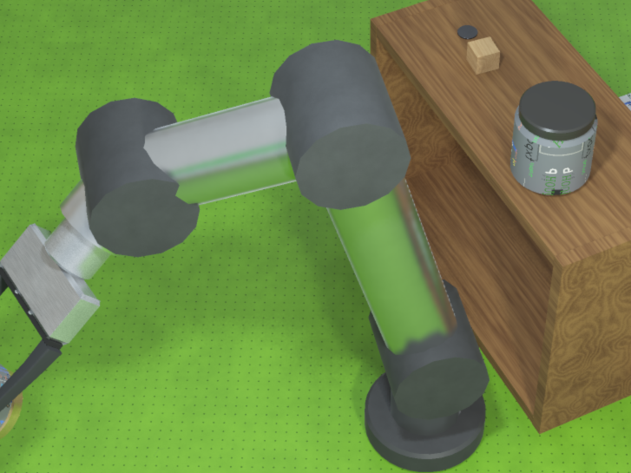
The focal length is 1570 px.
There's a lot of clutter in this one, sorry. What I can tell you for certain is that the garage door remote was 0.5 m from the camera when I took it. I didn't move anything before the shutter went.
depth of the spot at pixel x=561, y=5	2.4 m
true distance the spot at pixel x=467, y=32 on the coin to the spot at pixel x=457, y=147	0.3 m
